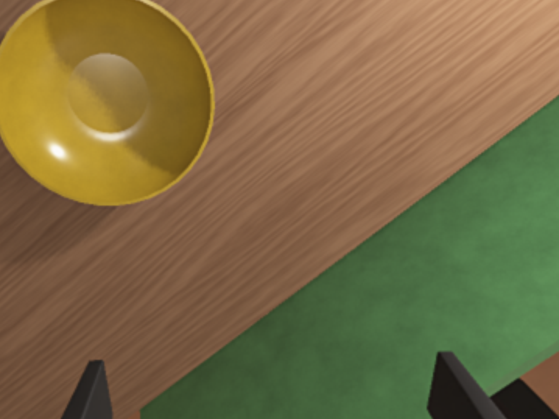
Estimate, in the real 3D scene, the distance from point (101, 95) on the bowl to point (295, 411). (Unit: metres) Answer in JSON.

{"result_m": 0.526}

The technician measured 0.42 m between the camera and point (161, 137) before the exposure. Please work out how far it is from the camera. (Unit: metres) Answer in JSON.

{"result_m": 0.42}

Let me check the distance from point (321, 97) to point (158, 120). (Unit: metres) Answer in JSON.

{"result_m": 0.164}

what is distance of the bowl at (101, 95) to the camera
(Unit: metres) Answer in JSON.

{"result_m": 0.393}

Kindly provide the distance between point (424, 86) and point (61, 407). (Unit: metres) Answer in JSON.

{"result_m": 0.562}

